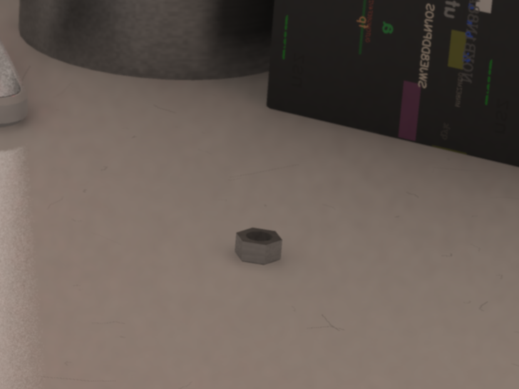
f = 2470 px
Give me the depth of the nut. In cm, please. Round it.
57 centimeters

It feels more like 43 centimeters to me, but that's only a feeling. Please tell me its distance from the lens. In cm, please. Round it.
57 centimeters

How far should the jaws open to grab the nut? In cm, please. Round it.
1 centimeter

